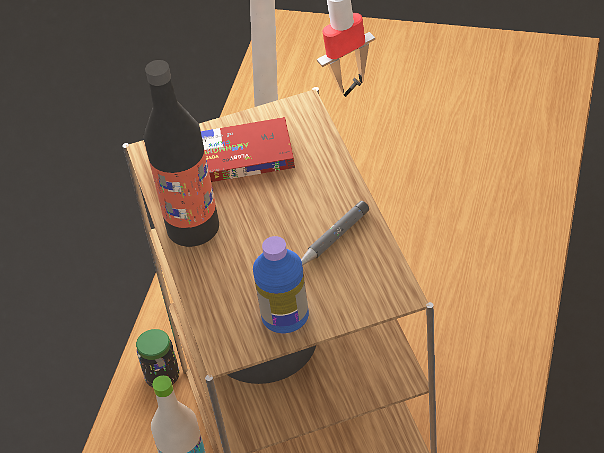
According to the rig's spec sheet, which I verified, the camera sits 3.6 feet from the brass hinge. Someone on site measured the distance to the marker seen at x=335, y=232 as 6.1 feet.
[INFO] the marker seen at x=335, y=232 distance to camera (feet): 6.1
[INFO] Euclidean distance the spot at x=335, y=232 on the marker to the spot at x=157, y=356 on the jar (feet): 2.2
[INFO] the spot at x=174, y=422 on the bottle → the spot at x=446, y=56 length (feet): 4.1
